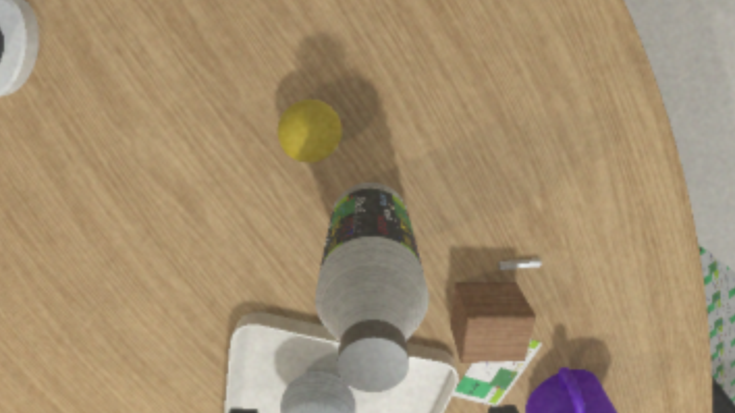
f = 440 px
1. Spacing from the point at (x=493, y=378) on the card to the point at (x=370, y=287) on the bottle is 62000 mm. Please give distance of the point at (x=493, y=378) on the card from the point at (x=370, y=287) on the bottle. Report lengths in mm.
Roughly 257 mm. The 62000 mm figure must have the wrong number or unit.
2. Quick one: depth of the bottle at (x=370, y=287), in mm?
Roughly 197 mm.
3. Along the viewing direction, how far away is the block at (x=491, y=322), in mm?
About 302 mm.
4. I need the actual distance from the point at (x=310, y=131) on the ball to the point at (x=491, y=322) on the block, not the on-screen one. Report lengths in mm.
Close to 183 mm.
